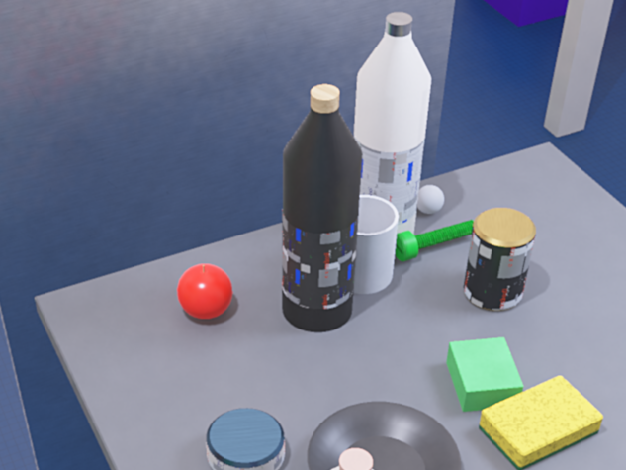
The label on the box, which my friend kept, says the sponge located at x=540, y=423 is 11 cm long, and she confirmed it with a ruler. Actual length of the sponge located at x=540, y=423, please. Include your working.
Actual span = 11.0 cm (as stated)
Answer: 11.0 cm
